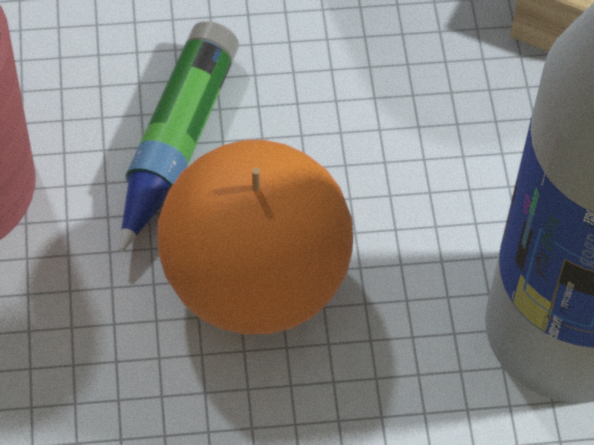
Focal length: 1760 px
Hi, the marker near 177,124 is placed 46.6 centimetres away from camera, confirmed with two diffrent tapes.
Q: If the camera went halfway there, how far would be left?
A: 23.3 centimetres
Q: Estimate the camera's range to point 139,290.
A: 45.5 centimetres
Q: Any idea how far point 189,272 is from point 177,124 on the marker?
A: 5.9 centimetres
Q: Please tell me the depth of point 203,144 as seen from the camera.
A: 48 centimetres
